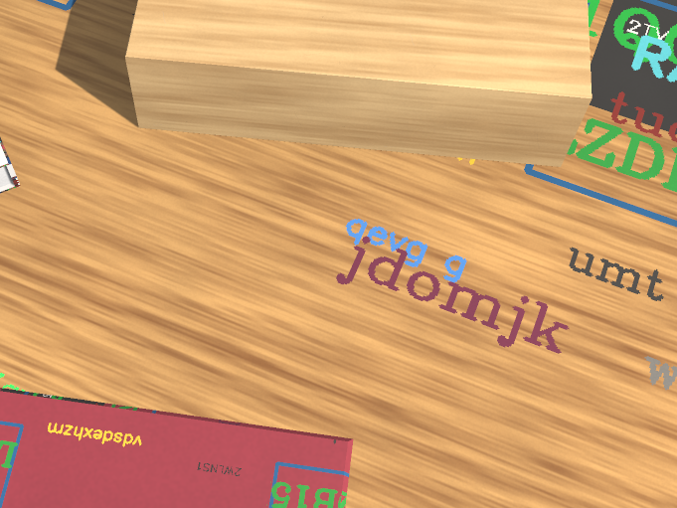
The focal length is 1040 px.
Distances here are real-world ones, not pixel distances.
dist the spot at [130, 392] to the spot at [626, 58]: 9.7 inches
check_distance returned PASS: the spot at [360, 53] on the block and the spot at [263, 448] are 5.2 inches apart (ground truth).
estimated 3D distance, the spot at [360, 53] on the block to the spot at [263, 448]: 5.2 inches
